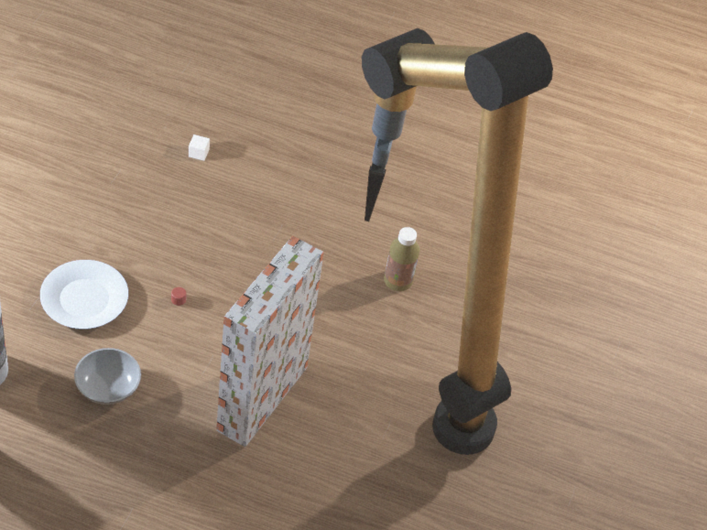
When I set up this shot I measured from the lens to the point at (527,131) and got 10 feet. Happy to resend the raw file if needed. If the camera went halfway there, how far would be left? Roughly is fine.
5 feet
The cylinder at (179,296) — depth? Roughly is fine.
About 9 feet
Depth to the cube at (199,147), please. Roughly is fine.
About 9 feet
